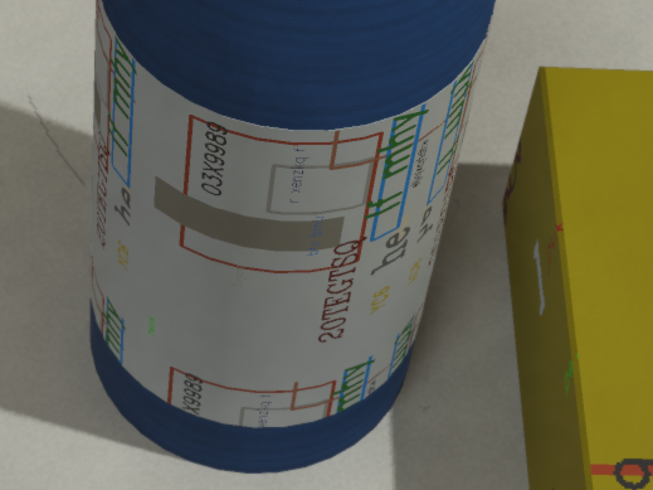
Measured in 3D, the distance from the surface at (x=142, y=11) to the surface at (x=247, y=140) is 2 cm.
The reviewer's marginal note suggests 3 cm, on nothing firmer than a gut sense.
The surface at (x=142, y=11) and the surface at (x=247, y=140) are 2 cm apart.
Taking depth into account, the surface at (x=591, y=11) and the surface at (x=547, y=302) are 9 cm apart.
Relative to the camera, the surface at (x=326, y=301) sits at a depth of 33 cm.
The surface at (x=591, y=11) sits 43 cm from the camera.
